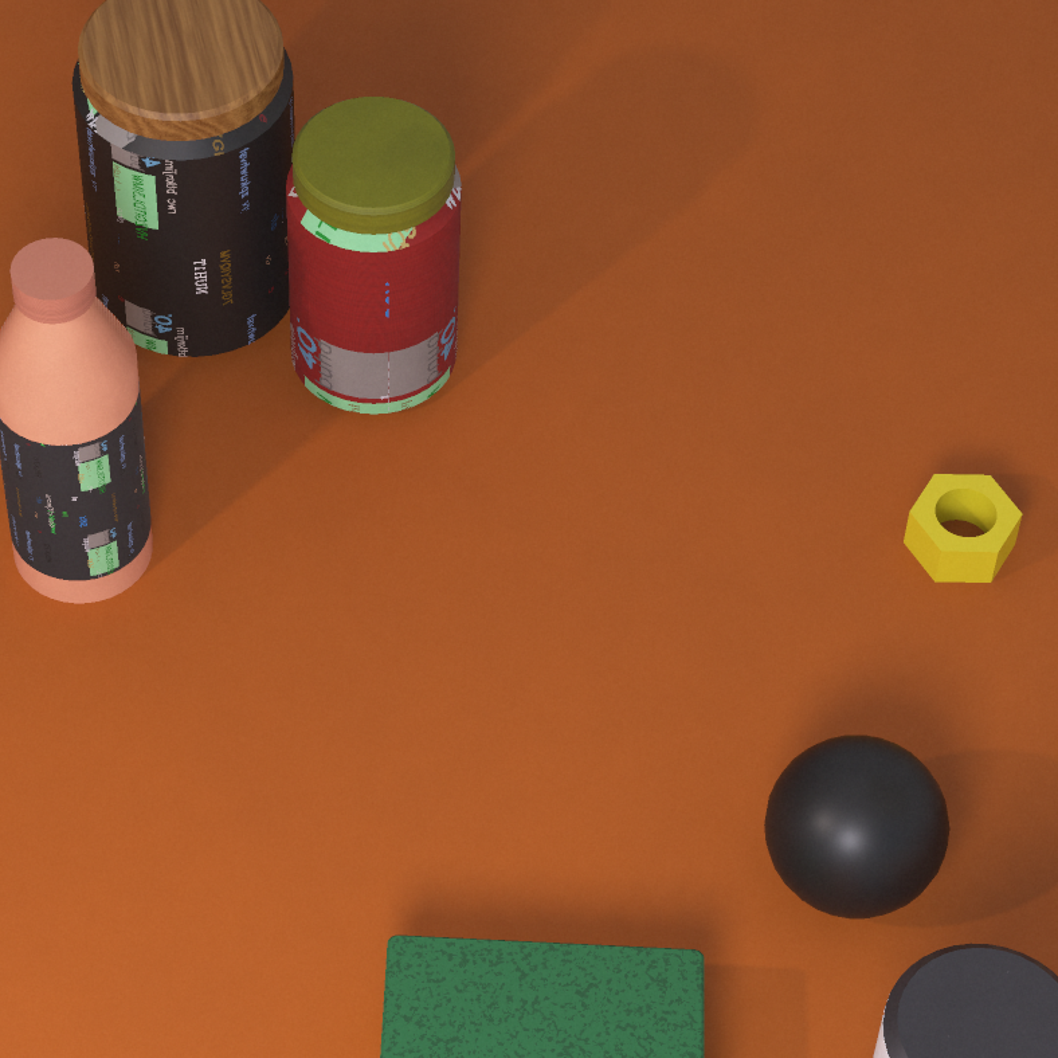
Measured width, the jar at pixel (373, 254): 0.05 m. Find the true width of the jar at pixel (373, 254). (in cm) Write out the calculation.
Actual size = 5.0 cm (from the question)
No estimate is needed, so the answer is 5.0 cm.
